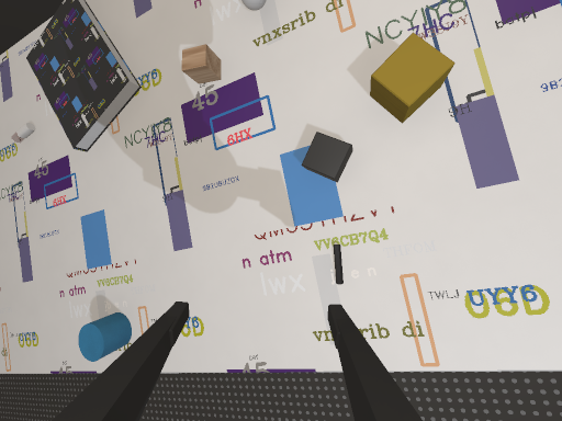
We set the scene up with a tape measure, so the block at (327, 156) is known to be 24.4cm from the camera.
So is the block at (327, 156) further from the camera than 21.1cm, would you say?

yes

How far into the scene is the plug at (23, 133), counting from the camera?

43.6cm

